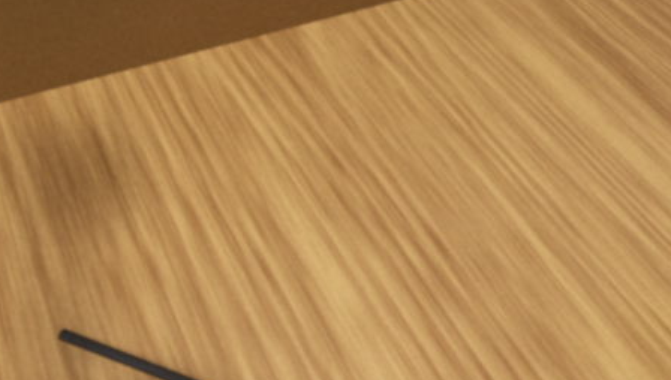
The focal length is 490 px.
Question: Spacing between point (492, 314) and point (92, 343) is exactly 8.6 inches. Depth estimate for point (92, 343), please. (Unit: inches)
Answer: roughly 8.8 inches

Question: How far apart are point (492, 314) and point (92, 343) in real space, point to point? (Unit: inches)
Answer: 8.6 inches

